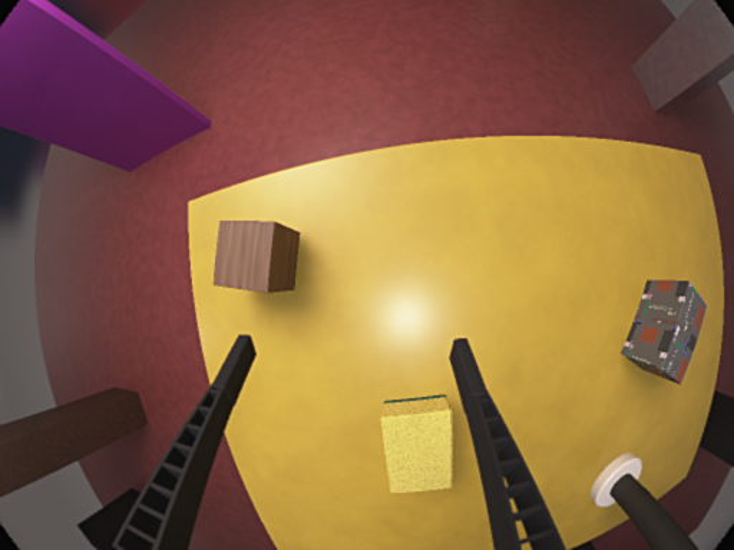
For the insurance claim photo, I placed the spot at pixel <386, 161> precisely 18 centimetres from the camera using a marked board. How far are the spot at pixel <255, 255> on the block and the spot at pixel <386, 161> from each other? 11 centimetres
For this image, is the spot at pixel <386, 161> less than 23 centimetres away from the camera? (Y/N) Y
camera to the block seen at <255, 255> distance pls 15 centimetres
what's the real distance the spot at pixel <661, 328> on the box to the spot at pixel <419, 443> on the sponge 20 centimetres
